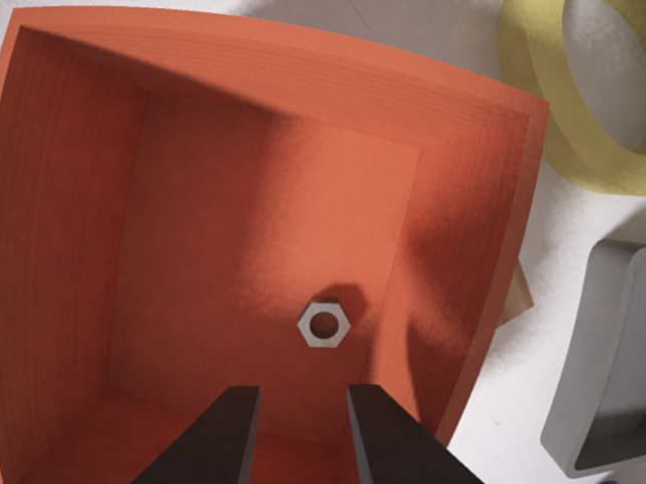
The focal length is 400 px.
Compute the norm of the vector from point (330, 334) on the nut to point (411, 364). Around 49 mm
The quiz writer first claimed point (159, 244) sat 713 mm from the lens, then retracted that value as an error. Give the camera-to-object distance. Around 140 mm
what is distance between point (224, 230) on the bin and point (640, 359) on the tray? Around 206 mm
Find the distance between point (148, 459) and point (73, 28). Around 129 mm
